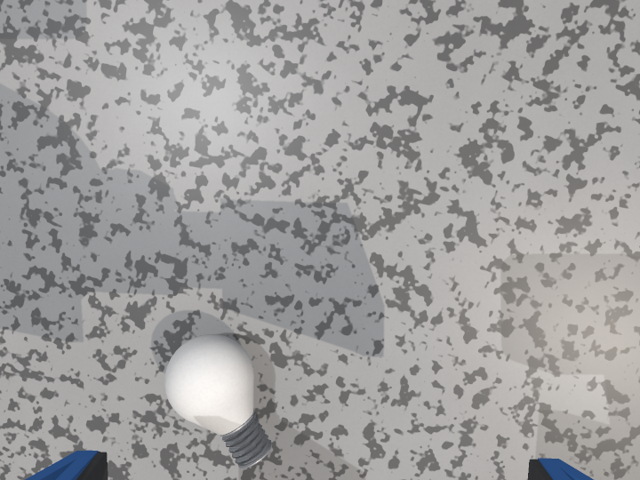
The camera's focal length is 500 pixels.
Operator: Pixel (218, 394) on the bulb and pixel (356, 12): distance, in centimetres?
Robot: 11.5
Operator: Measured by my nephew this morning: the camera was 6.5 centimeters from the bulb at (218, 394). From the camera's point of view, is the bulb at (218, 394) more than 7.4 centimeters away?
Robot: No.
